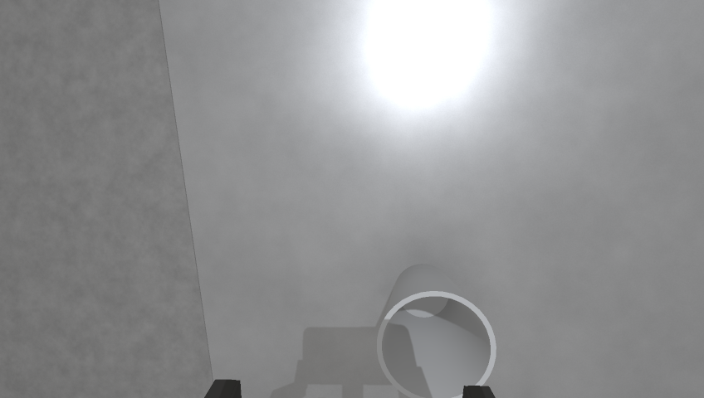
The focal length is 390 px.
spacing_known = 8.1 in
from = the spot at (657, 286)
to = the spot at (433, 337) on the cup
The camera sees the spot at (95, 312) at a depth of 63 in.
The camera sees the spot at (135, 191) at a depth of 60.4 in.
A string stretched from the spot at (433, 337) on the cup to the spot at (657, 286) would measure 8.1 in.
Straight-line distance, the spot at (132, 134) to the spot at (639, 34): 64.1 in.
